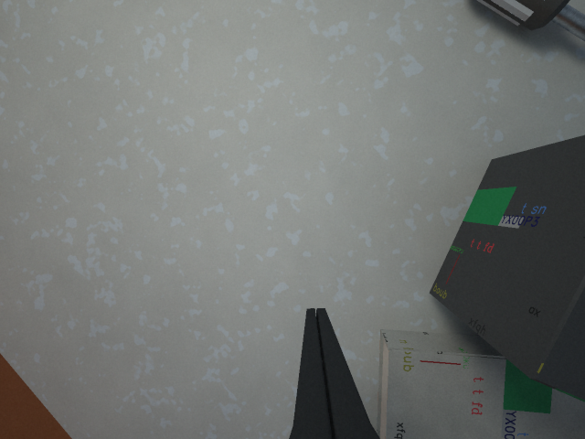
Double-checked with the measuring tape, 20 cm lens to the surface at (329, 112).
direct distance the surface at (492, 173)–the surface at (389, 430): 18.5 cm
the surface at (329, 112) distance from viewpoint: 20 cm
